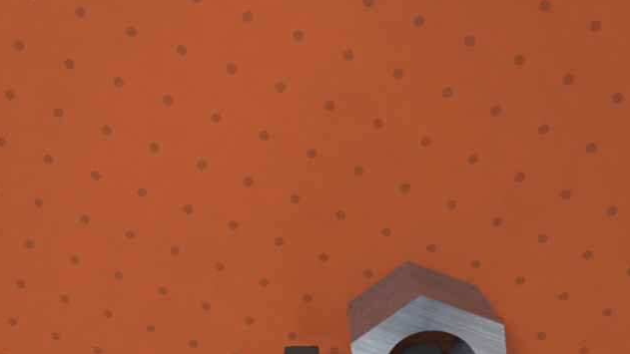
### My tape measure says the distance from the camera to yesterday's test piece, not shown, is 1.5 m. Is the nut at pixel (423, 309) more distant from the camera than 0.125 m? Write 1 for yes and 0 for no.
0

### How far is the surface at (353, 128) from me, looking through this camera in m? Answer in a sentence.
I'd say 0.115 m.

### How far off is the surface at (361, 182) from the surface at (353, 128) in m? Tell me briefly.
Estimated: 0.016 m.

